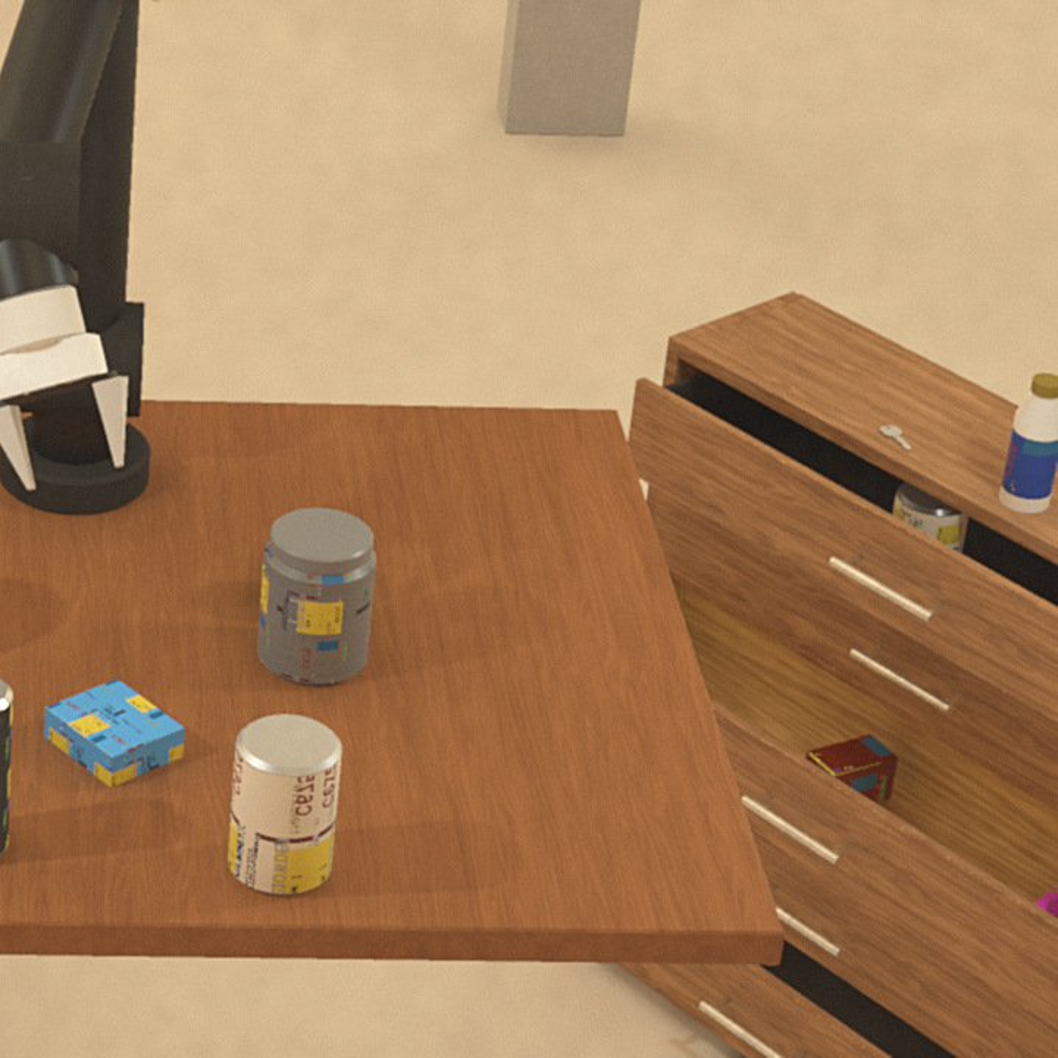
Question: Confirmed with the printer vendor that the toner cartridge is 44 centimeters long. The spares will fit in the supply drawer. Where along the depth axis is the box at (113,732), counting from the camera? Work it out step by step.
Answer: True size ≈ 8.9 cm
Edges: (68, 698), (159, 766)
Size in the image = sqrt((159 - 68)^2 + (766 - 698)^2) = 114 px
Focal length ≈ 3490 px
Distance = focal length * true size / size in the image = 3490 * 8.9 / 114 = 272.5 cm
